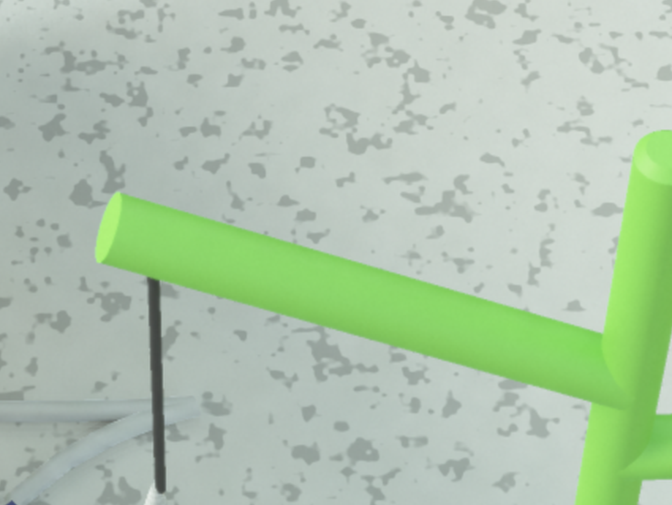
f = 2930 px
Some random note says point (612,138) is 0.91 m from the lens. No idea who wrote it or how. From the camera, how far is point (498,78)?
Approximately 1.011 m.
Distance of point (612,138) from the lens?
Estimated at 0.996 m.
